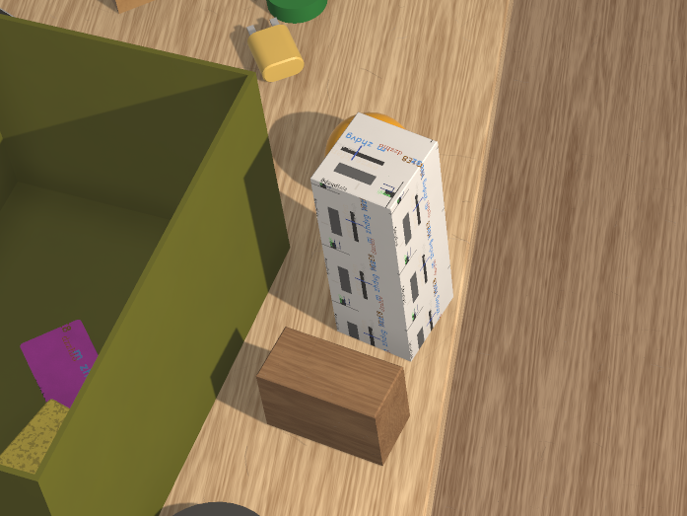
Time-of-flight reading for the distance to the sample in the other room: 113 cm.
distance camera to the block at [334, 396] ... 166 cm
